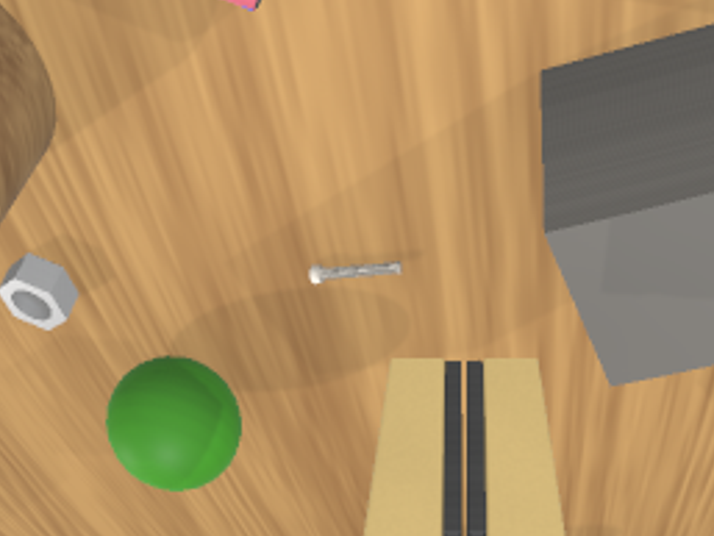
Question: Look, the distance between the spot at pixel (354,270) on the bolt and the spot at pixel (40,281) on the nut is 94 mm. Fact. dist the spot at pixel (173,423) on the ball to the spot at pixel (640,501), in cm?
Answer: 17.4 cm

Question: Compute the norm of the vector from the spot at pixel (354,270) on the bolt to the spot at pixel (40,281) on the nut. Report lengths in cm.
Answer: 9.4 cm

